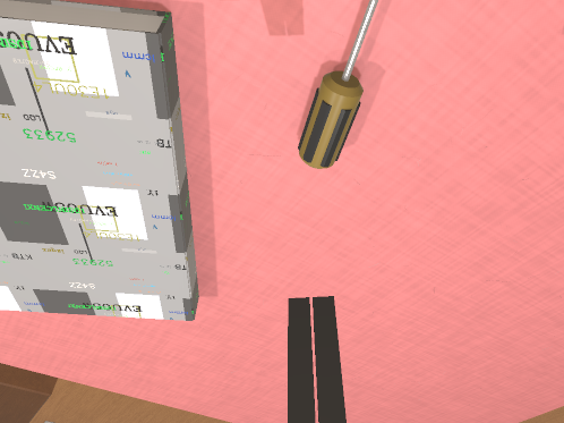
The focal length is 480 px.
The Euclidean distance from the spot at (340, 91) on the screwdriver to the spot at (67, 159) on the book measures 0.146 metres.
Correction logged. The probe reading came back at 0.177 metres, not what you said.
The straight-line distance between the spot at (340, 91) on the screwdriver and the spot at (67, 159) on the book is 0.177 metres.
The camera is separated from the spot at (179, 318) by 0.44 metres.
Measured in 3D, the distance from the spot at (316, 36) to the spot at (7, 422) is 1.973 metres.
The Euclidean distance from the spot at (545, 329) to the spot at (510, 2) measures 0.364 metres.
